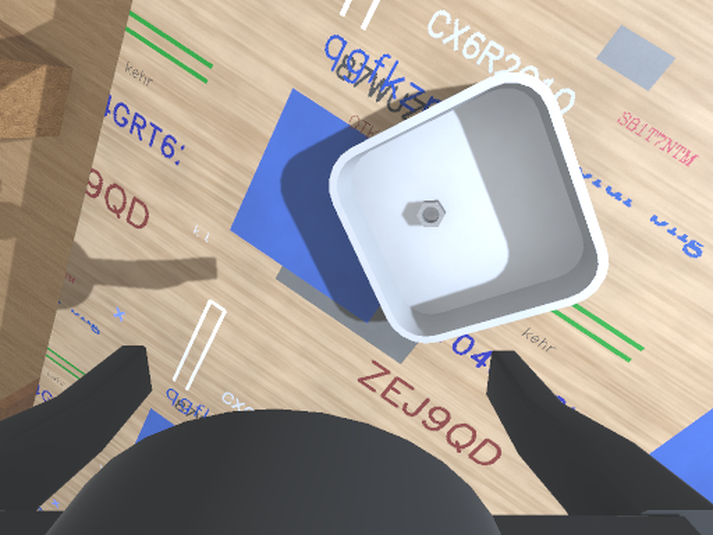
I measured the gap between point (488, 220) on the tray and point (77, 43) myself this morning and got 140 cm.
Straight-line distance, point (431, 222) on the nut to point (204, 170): 17.5 cm.
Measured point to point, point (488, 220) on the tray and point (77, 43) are 140 cm apart.
